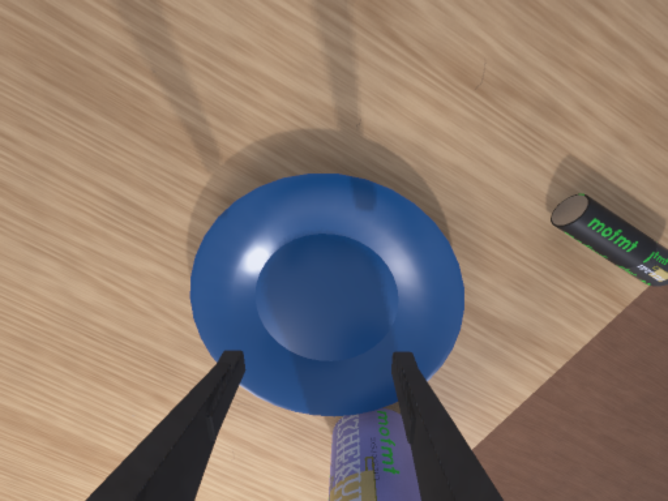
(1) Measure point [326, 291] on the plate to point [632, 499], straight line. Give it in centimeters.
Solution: 184 cm
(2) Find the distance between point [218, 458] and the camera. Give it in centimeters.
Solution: 25 cm
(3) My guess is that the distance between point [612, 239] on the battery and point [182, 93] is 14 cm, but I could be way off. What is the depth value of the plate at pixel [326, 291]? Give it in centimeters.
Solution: 19 cm
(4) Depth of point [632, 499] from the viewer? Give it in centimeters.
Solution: 116 cm
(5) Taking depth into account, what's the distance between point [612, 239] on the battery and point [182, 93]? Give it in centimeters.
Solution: 25 cm
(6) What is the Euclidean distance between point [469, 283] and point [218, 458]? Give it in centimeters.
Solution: 26 cm
